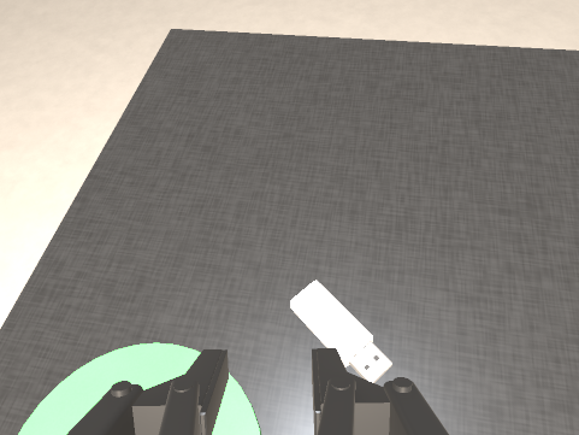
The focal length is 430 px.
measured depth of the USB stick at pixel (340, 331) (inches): 6.6
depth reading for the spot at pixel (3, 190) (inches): 57.1
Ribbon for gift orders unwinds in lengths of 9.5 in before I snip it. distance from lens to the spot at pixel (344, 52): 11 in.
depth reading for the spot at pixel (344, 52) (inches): 11
